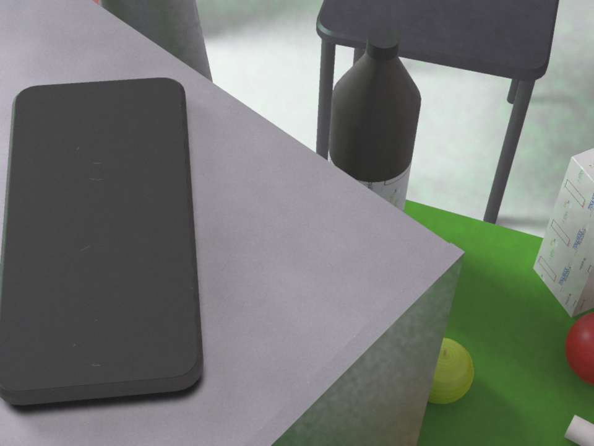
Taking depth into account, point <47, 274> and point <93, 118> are 3 in apart.
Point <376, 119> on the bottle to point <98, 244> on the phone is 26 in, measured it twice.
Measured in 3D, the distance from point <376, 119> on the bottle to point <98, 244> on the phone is 26 in.
